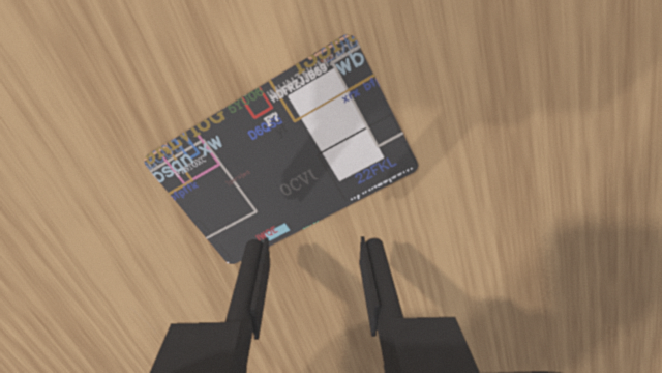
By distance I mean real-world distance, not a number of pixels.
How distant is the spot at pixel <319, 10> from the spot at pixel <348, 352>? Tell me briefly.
Close to 14.6 cm.
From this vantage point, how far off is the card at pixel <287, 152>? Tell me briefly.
Estimated at 13.2 cm.
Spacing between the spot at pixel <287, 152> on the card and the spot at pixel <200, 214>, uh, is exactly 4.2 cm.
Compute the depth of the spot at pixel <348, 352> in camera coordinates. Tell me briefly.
Depth: 17.2 cm.
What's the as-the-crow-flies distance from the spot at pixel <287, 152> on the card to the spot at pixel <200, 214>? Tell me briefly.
It comes to 4.2 cm.
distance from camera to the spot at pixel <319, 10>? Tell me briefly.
It's 11.3 cm away.
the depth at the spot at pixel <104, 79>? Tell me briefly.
12 cm from the camera.
